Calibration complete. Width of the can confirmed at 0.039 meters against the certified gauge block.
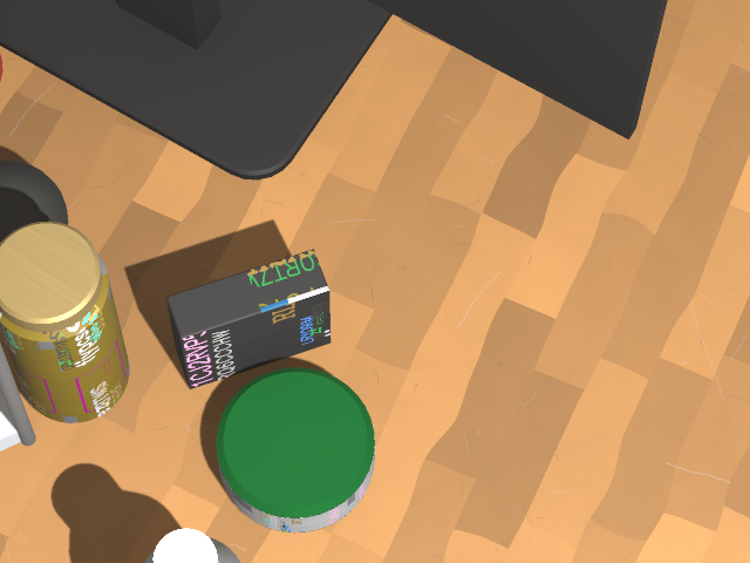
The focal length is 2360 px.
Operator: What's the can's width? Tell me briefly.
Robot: 0.039 meters, as you mentioned.
